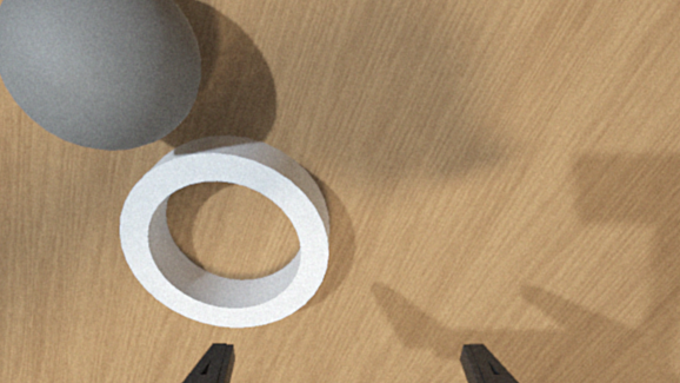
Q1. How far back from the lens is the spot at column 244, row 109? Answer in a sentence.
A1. The camera is separated from the spot at column 244, row 109 by 195 mm.

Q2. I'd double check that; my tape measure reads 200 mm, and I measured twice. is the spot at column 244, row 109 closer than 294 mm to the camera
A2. Yes

